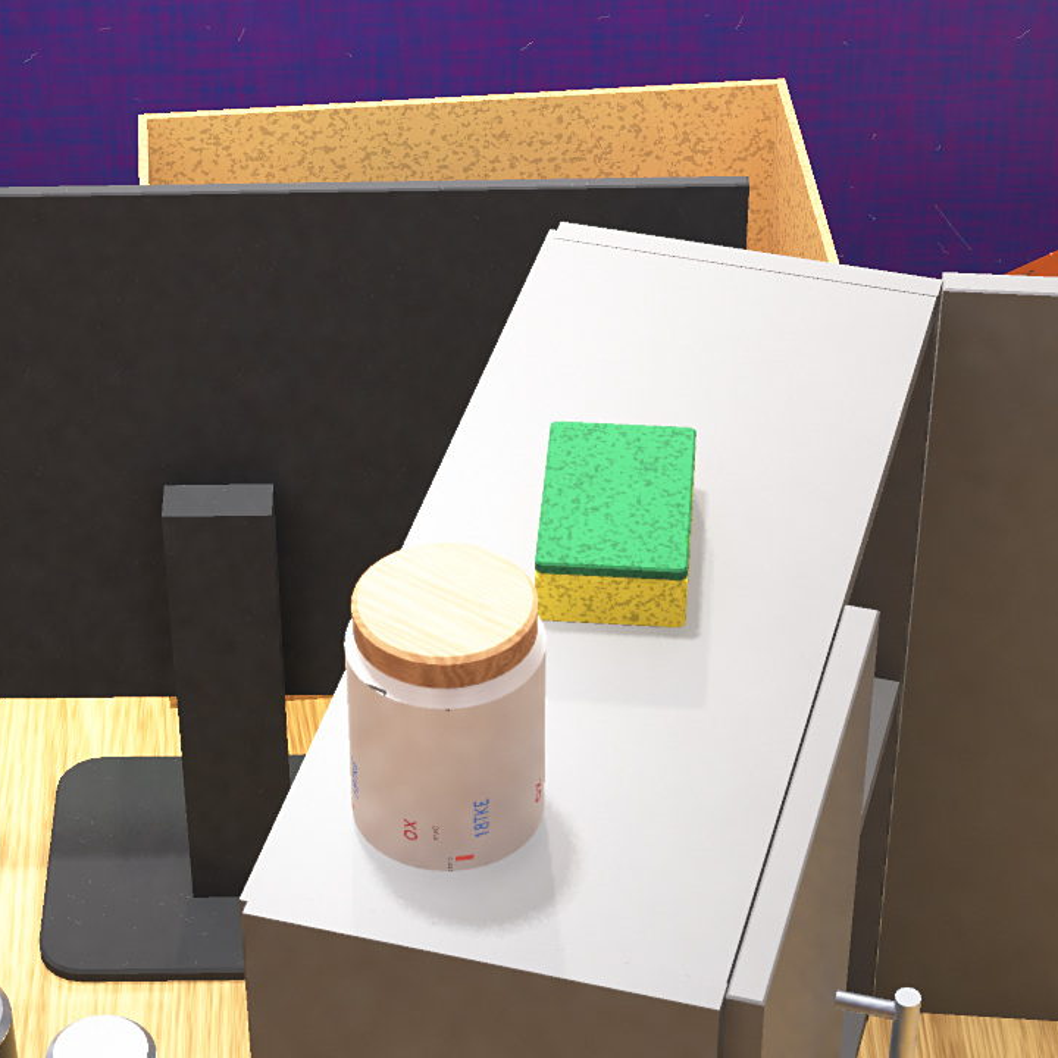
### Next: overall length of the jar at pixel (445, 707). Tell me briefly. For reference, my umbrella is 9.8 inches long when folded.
4.7 inches end to end.

